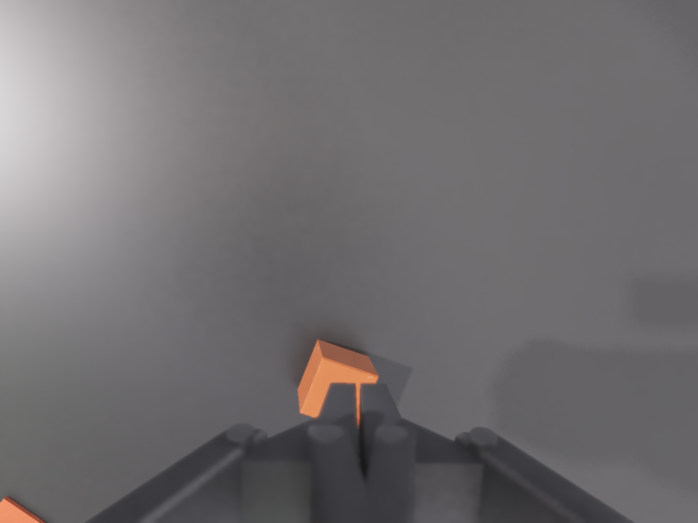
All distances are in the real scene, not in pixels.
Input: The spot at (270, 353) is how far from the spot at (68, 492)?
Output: Going straight from the spot at (68, 492) to the spot at (270, 353) covers 11 centimetres.
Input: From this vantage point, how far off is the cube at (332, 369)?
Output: In camera coordinates, the cube at (332, 369) has a depth of 21 centimetres.
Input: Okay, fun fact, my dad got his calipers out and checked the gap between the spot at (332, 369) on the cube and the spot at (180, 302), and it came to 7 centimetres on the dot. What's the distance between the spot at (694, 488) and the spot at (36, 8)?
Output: The spot at (694, 488) and the spot at (36, 8) are 38 centimetres apart.
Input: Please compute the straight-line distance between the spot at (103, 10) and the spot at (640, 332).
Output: In the real scene, the spot at (103, 10) and the spot at (640, 332) are separated by 28 centimetres, point to point.
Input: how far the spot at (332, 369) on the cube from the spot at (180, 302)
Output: A string stretched from the spot at (332, 369) on the cube to the spot at (180, 302) would measure 7 centimetres.
